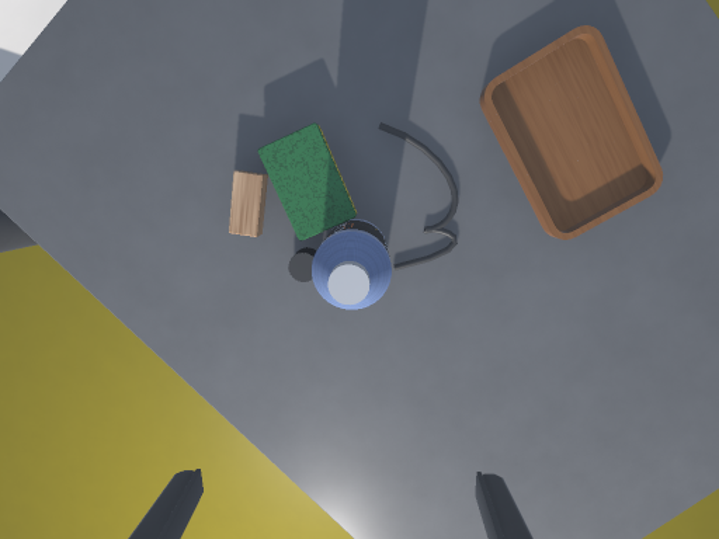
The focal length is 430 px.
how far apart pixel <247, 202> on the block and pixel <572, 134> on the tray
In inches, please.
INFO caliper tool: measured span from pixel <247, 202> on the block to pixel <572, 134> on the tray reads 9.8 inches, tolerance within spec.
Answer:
9.8
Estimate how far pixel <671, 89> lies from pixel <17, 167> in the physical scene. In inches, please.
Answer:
19.9
